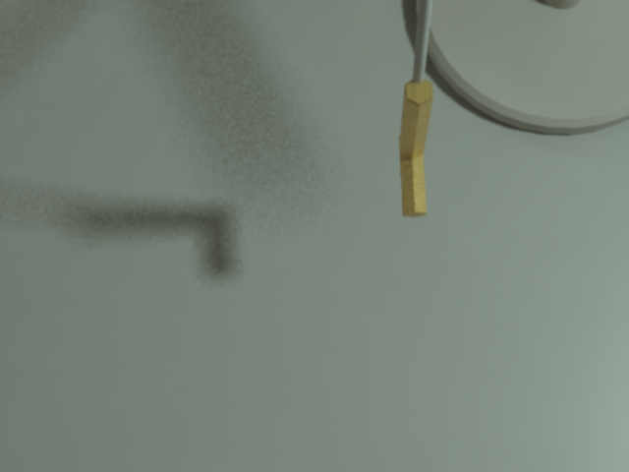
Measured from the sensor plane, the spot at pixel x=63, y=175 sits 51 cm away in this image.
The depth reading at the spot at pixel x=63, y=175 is 51 cm.
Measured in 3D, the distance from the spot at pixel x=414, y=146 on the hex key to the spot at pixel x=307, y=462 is 17 cm.
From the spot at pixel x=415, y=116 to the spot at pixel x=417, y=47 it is 4 cm.
